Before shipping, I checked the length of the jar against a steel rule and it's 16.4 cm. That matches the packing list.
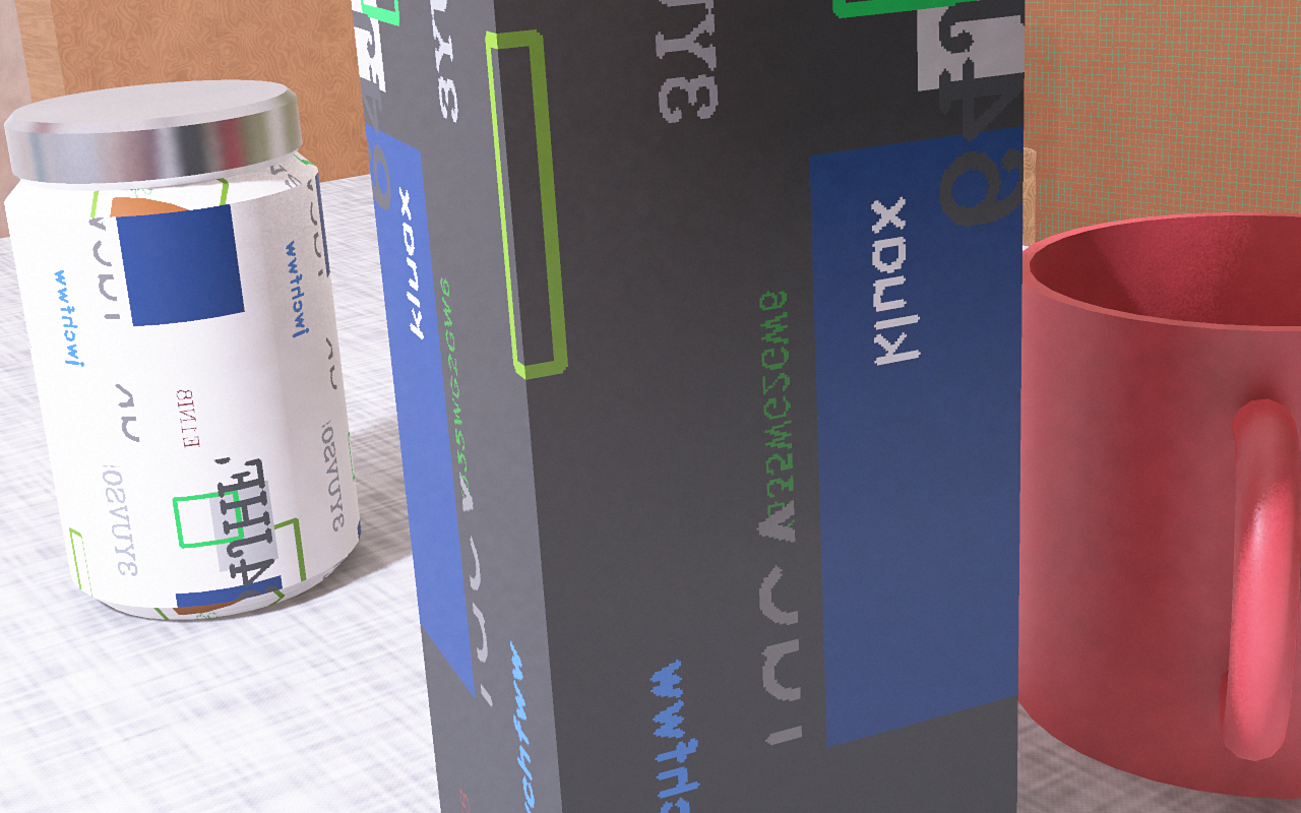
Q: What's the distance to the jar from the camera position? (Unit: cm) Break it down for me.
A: True span = 16.4 cm (as stated)
Endpoints: (148, 84), (214, 616)
Span in pixels = sqrt((214 - 148)**2 + (616 - 84)**2) = 536 px
Focal length ~ 1740 px
Depth = focal length * true span / span in pixels = 1740 * 16.4 / 536 = 53.2 cm
